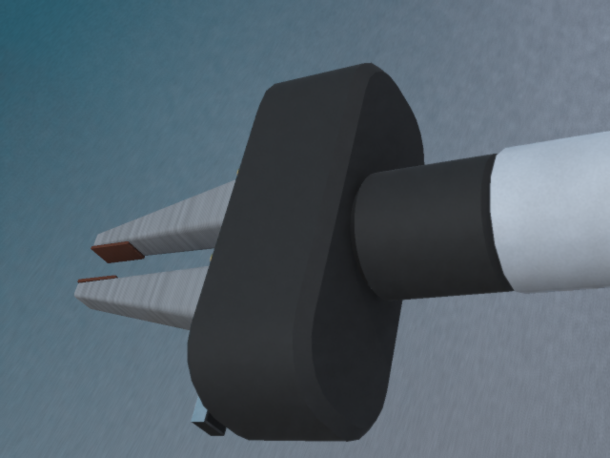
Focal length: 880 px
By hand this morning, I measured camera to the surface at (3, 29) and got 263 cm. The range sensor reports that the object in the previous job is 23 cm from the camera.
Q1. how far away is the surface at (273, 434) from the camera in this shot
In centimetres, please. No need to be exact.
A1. 26 cm.

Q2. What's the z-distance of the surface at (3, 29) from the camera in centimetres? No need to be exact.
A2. 263 cm.

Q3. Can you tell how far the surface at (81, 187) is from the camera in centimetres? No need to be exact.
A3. 214 cm.

